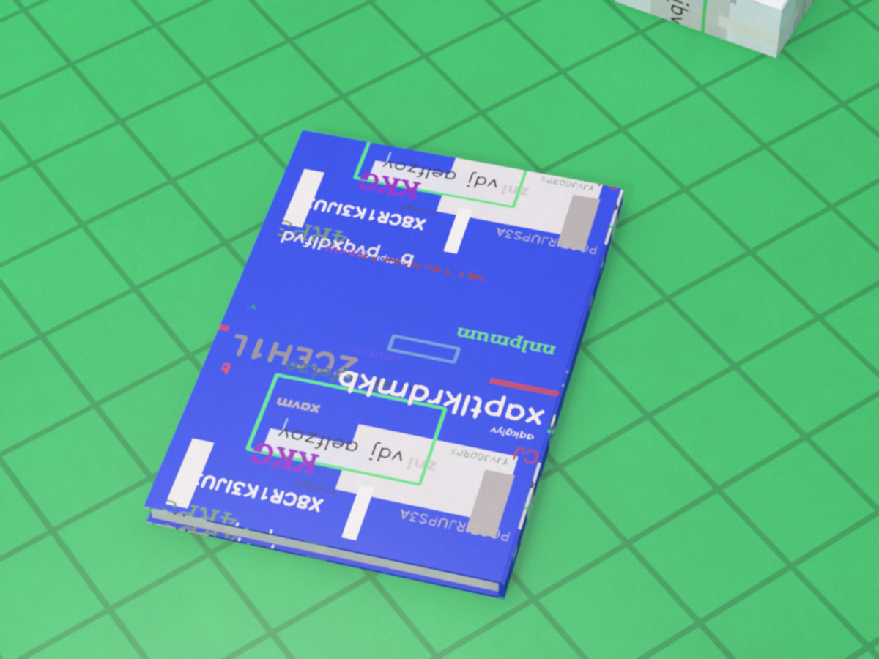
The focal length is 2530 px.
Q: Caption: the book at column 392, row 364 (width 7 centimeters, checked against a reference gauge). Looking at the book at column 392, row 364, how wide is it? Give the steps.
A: Physical size ≈ 7.0 cm (from the question)
No estimate is needed, so the answer is 7.0 cm.
